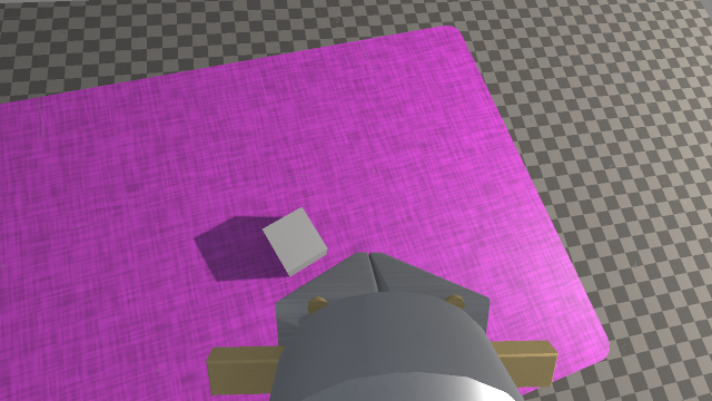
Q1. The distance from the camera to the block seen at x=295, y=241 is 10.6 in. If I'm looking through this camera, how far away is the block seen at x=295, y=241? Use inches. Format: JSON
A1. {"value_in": 10.6}

